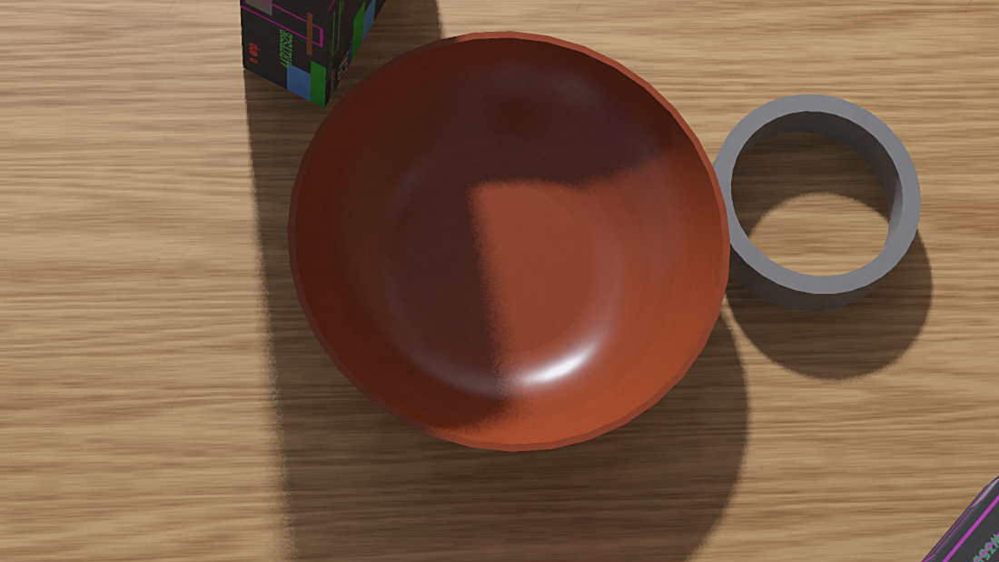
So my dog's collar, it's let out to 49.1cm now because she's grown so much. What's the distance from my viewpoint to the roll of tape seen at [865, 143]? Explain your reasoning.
Real size ≈ 8.7 cm
Edges: (727, 215), (919, 185)
Size in the image = sqrt((919 - 727)^2 + (215 - 185)^2) = 194 px
Focal length ≈ 2270 px
Depth = focal length * real size / size in the image = 2270 * 8.7 / 194 = 101.8 cm
